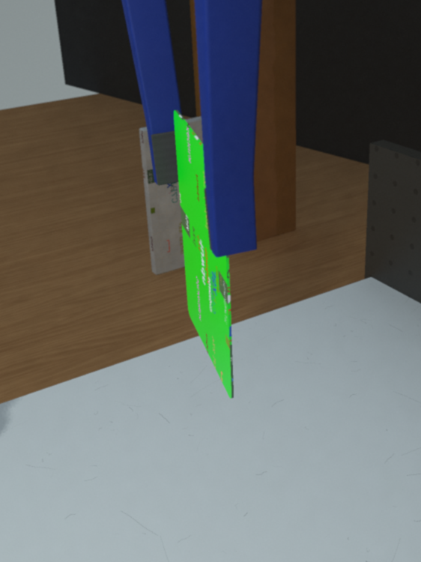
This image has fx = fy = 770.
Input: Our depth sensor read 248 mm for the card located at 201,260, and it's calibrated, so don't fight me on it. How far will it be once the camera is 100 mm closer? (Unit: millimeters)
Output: It works out to 148 mm.
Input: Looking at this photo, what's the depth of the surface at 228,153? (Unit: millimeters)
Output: It's 190 mm away.
